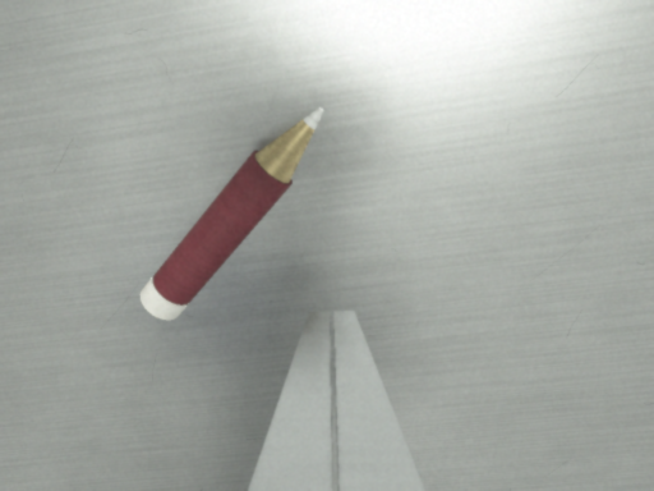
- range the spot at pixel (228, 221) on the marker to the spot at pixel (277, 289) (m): 0.042
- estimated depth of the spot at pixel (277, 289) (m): 0.197
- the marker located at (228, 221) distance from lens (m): 0.167
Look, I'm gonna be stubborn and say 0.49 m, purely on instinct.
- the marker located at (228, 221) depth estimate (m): 0.167
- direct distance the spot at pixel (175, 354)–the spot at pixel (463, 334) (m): 0.121
